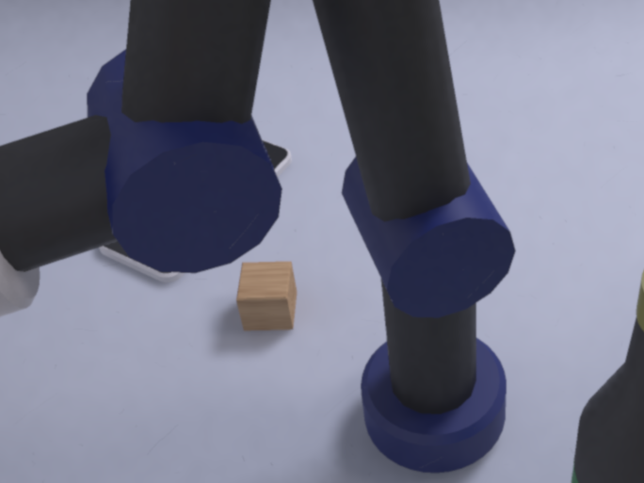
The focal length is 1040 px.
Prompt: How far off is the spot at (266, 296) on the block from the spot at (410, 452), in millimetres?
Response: roughly 136 millimetres

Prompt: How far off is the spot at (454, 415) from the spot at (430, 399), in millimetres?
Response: roughly 18 millimetres

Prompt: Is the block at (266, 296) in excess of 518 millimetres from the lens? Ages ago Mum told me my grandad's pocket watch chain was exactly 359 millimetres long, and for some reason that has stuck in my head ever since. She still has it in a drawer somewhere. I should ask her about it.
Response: yes

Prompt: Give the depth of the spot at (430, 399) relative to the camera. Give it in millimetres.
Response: roughly 547 millimetres

